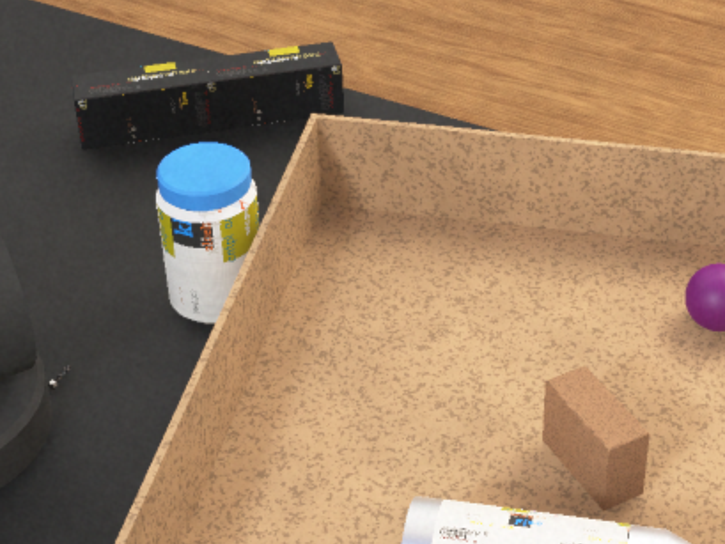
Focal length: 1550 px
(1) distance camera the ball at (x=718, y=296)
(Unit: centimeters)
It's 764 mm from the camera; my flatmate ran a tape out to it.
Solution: 76.4
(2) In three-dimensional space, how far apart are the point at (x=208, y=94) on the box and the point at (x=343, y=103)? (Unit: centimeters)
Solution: 8.4
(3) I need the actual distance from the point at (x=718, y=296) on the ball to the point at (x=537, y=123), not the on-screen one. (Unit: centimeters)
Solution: 140.7
